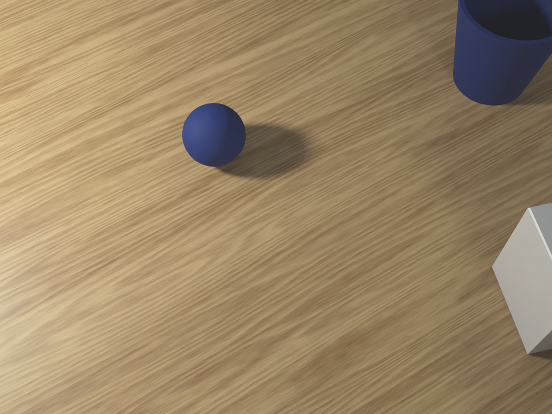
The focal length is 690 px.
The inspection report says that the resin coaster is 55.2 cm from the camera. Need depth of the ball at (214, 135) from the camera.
44.4 cm

